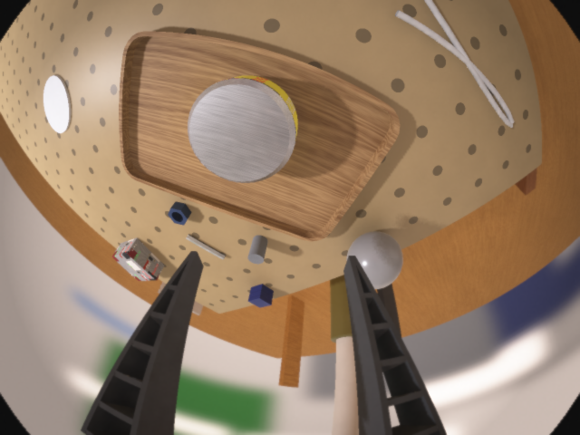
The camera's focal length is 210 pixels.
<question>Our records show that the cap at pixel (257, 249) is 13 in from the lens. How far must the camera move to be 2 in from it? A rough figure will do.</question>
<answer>11 in</answer>
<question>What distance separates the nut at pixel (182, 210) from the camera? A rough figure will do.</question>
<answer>12 in</answer>
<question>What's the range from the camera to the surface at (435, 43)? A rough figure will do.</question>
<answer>5 in</answer>
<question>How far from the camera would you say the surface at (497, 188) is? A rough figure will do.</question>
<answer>9 in</answer>
